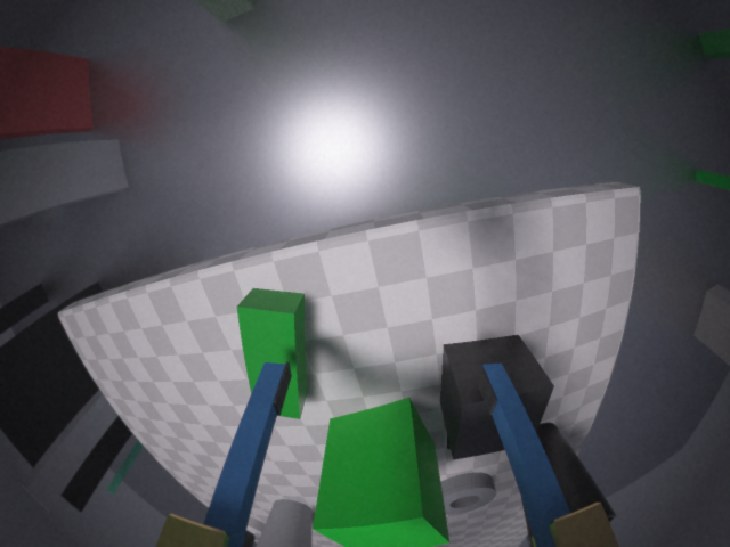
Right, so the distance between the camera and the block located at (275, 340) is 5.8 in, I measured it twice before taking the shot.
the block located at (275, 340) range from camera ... 5.8 in
